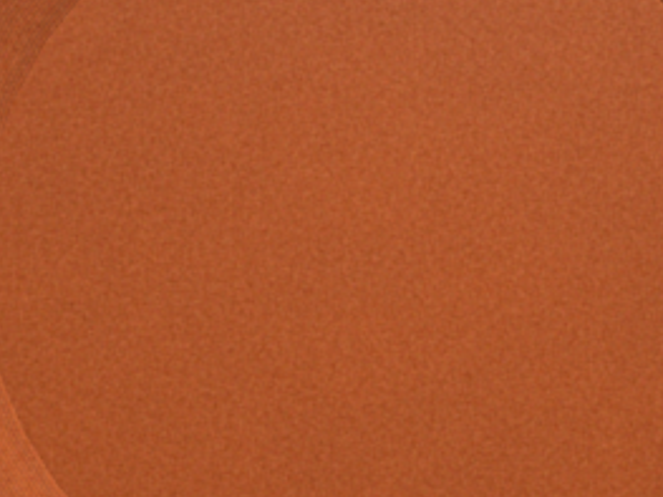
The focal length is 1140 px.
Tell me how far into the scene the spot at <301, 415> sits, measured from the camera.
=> I'd say 20.9 centimeters.
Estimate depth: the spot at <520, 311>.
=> Roughly 20.6 centimeters.
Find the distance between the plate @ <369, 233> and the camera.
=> Around 20.5 centimeters.
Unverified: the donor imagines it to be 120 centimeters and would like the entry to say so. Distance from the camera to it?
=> That's 20.5 centimeters.
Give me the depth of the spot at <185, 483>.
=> About 21 centimeters from the camera.
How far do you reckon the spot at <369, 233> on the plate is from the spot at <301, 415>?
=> Estimated: 3.6 centimeters.
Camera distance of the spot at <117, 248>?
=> About 20.6 centimeters.
